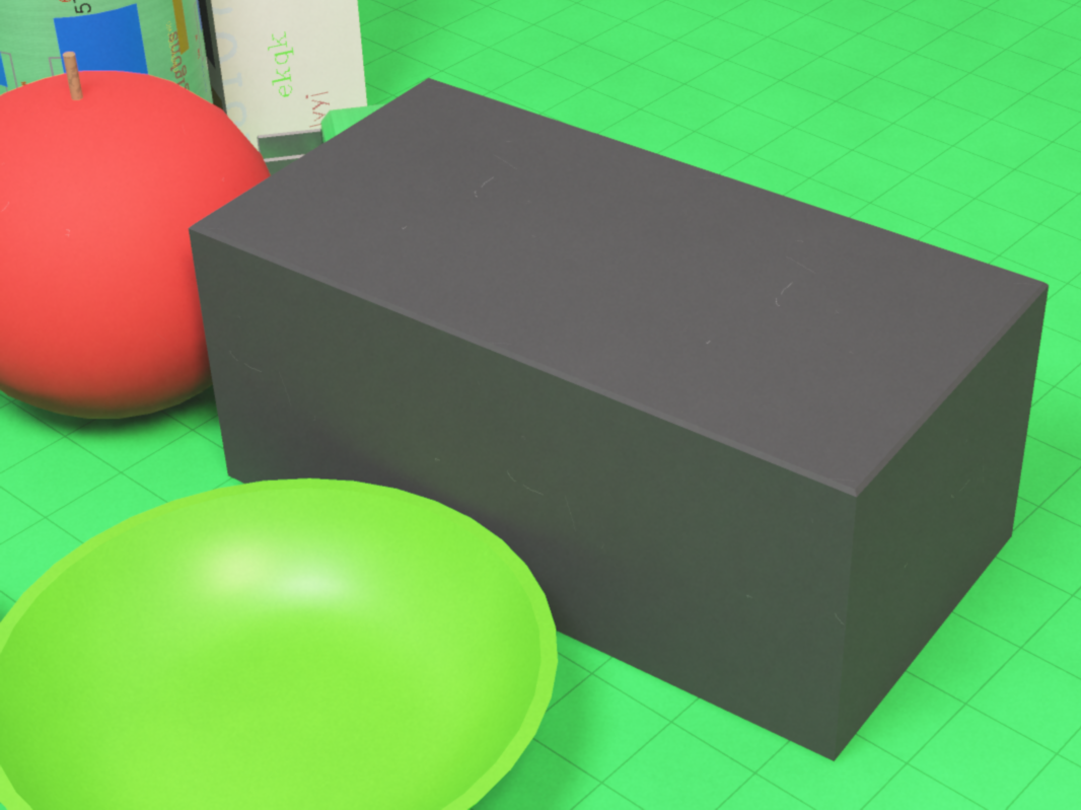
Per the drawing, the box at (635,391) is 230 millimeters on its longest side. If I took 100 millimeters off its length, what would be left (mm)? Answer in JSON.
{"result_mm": 130}
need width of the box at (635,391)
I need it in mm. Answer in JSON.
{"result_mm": 123}
